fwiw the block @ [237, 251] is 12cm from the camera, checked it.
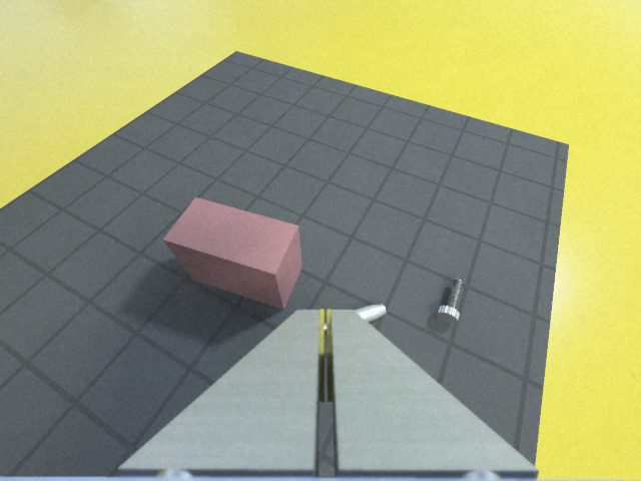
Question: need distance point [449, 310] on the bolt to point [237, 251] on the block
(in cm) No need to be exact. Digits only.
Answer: 10

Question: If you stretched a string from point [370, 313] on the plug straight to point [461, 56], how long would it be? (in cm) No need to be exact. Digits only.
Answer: 28

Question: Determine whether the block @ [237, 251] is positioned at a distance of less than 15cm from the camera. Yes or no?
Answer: Yes

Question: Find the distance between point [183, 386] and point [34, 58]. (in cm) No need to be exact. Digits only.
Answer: 35

